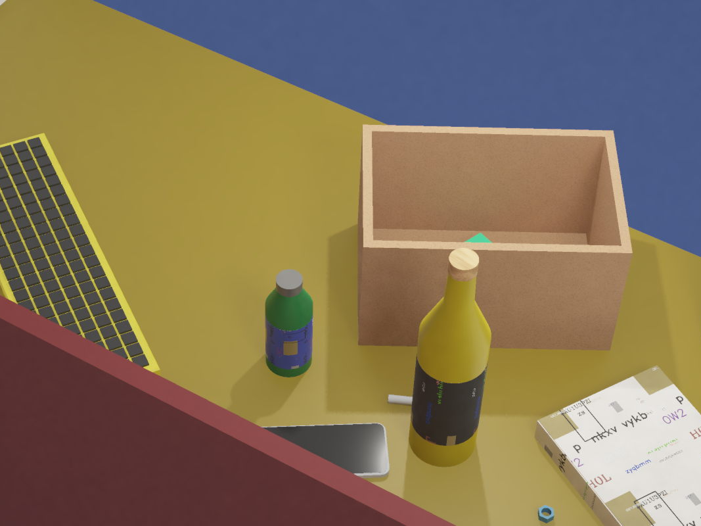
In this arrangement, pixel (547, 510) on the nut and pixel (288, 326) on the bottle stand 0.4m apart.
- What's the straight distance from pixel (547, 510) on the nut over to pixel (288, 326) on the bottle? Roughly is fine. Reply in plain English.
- It comes to 0.4m.
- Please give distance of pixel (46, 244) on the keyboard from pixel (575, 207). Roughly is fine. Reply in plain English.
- Straight line: 0.7m.
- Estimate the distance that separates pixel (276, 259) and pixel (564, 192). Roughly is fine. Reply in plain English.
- 0.4m
